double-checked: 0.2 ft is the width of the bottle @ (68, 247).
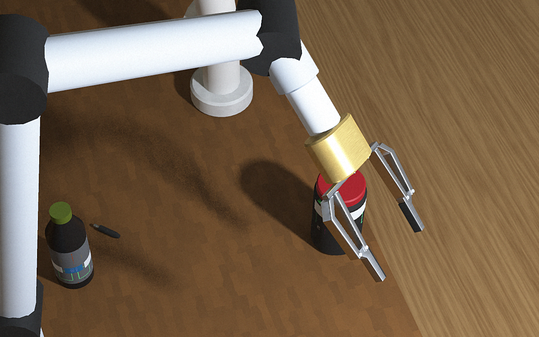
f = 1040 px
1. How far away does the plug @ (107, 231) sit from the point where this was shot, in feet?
5.8 ft
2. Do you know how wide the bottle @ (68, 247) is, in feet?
0.2 ft
